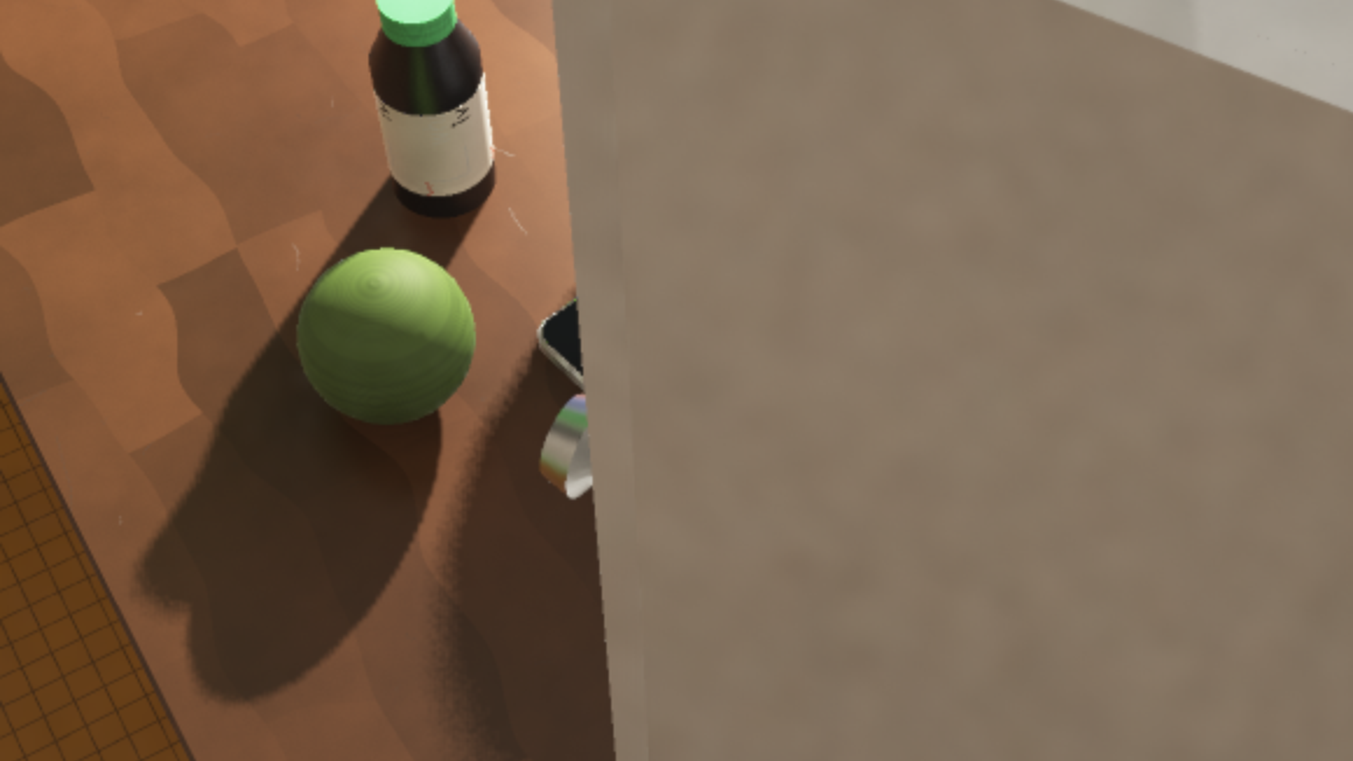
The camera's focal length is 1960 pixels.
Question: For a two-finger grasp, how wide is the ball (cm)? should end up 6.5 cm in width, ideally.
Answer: 6.8 cm.

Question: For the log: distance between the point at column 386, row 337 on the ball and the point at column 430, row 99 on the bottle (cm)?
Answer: 11.2 cm.

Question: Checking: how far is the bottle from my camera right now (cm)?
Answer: 79.5 cm.

